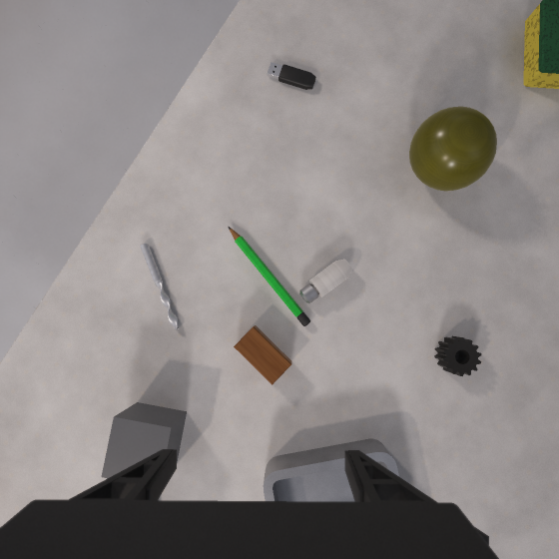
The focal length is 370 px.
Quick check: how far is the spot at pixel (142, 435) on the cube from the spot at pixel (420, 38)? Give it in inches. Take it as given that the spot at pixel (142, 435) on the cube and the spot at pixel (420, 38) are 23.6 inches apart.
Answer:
23.6 inches
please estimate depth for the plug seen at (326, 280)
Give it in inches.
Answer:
Approximately 17.4 inches
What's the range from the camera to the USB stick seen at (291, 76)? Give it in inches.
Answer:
Approximately 18.9 inches
